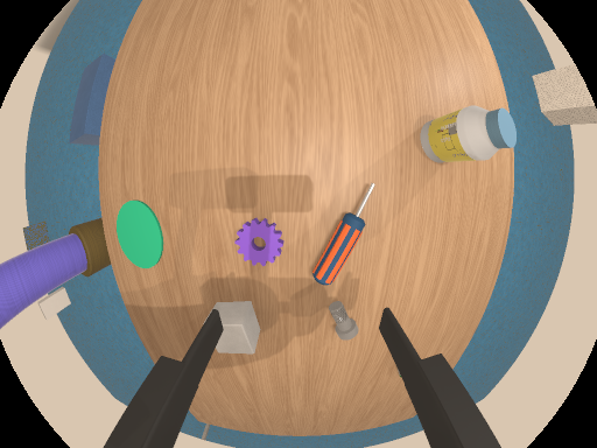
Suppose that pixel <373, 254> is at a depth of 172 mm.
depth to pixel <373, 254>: 172 mm
